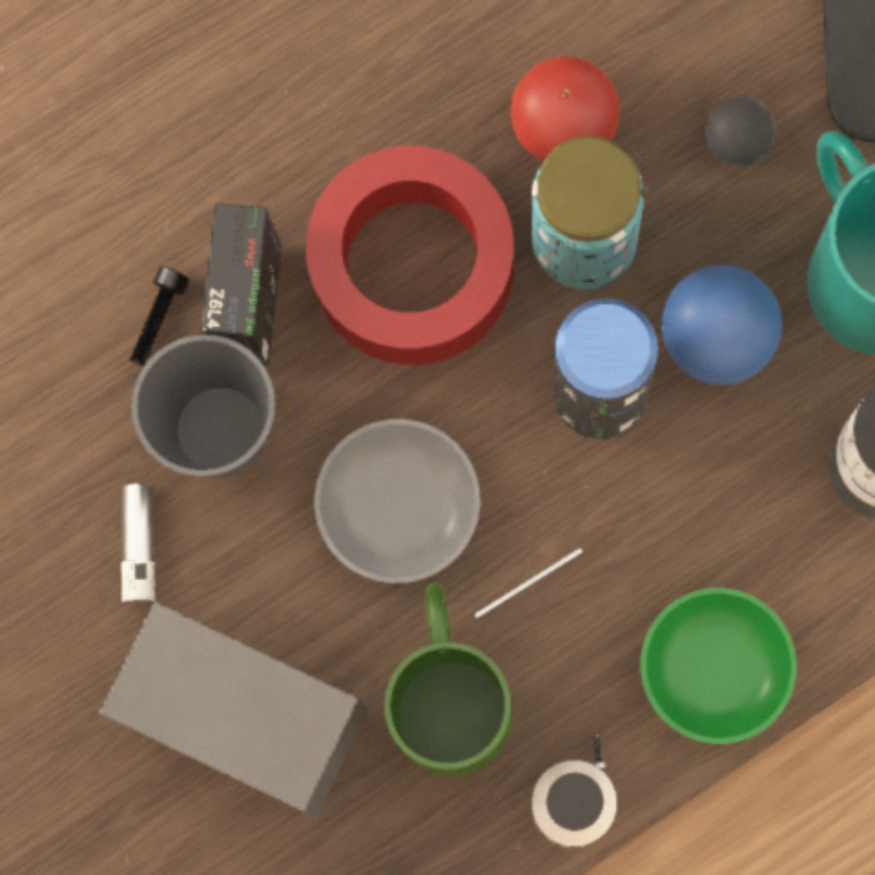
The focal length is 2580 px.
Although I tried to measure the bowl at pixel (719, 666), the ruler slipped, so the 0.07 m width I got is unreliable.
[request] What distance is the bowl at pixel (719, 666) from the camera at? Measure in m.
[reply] 1.44
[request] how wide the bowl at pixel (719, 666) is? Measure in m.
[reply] 0.08
